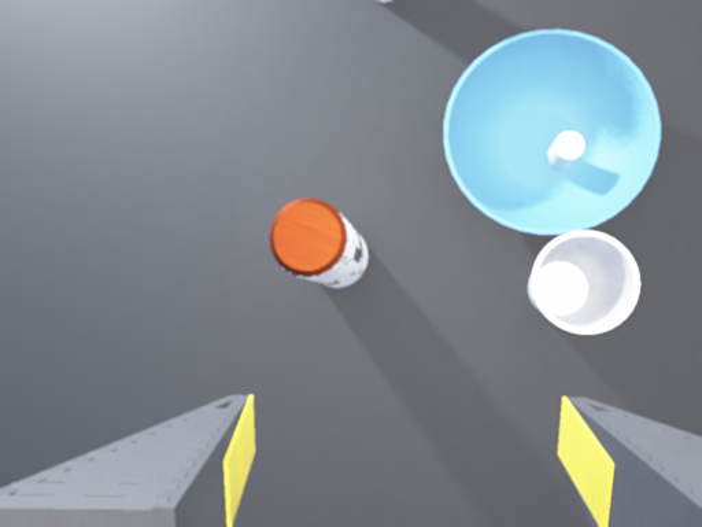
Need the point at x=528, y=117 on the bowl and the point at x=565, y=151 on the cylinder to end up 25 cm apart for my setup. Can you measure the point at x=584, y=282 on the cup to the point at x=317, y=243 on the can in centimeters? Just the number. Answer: 24
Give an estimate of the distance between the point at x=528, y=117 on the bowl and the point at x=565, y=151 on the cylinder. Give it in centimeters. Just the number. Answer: 6
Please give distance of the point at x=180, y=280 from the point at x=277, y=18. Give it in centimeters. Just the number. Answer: 25
